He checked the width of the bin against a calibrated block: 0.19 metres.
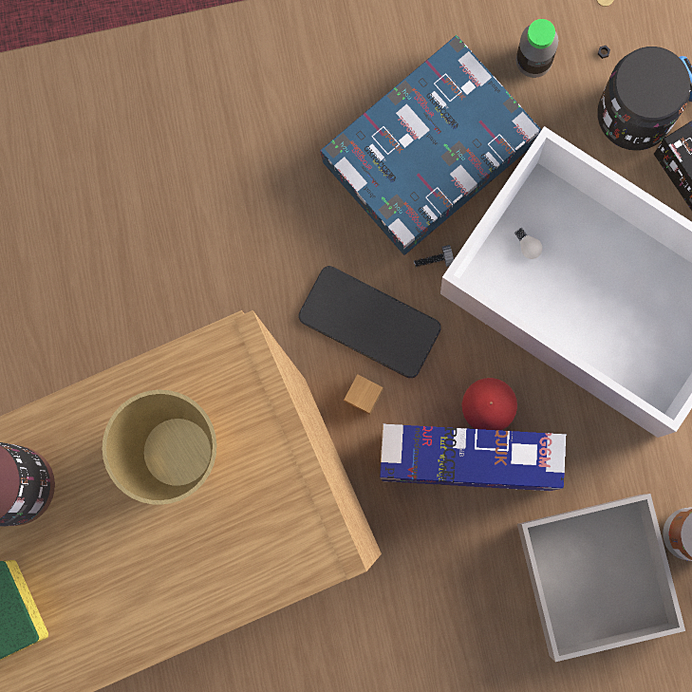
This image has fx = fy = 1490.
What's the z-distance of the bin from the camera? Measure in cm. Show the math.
Actual span = 19.0 cm (from the question)
Edge pixels: (535, 593), (667, 561)
Span in pixels = sqrt((667 - 535)^2 + (593 - 561)^2) = 136 px
Depth = focal length * actual span / span in pixels = 1490 * 19.0 / 136 = 208.2 cm
